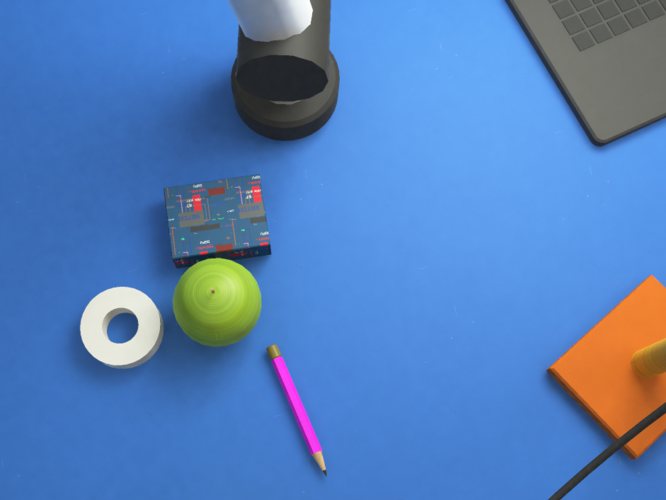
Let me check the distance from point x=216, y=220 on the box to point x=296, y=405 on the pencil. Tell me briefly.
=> Roughly 18 centimetres in a straight line.
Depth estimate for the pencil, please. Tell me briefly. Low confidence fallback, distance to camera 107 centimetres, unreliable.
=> Around 70 centimetres.
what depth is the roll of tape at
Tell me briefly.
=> Maybe 71 centimetres.
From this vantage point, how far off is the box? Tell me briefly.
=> 72 centimetres.
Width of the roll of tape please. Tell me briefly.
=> roughly 7 centimetres
